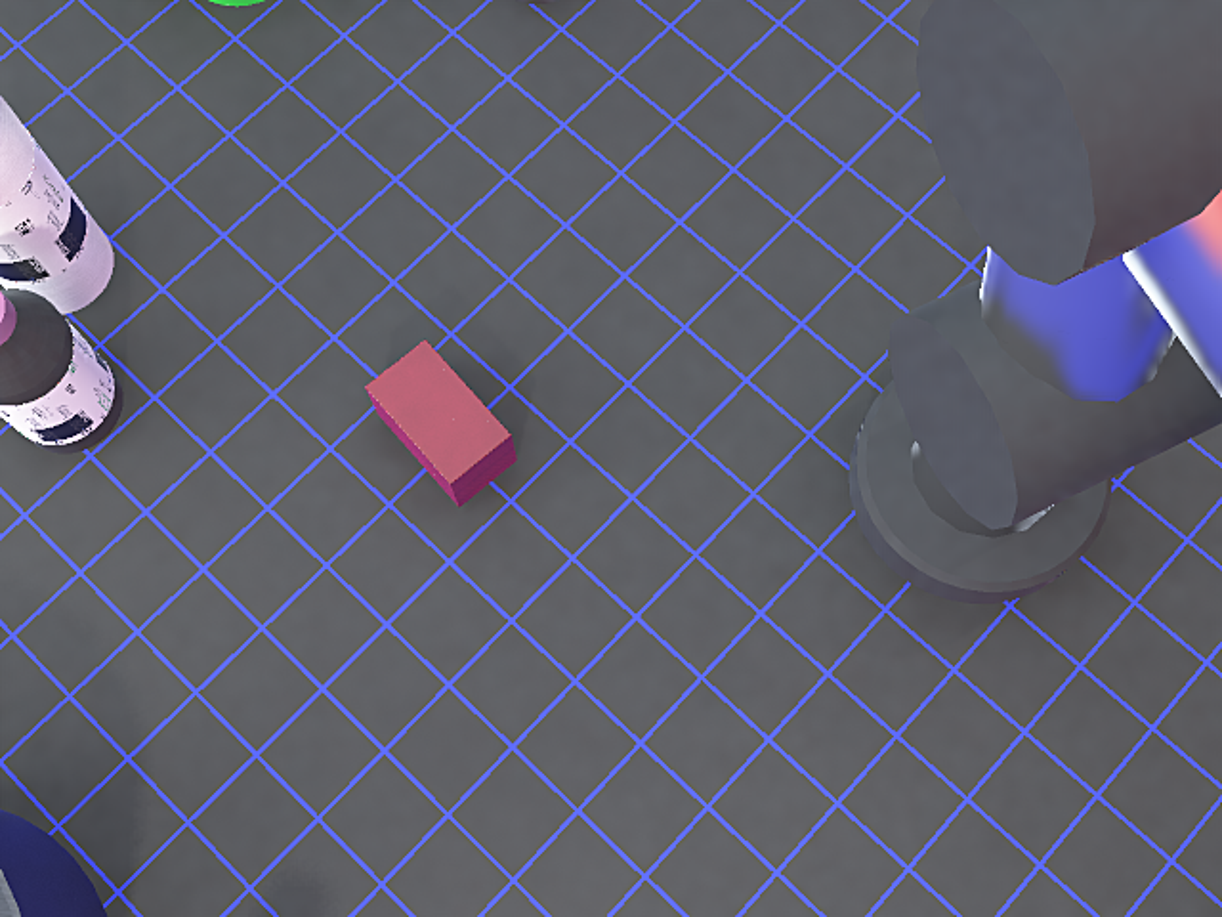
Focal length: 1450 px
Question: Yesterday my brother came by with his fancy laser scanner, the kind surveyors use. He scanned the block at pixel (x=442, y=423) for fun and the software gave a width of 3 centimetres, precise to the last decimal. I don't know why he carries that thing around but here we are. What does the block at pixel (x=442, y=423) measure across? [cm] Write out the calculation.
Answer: True size = 3.0 cm, as given
So the width is 3.0 cm.
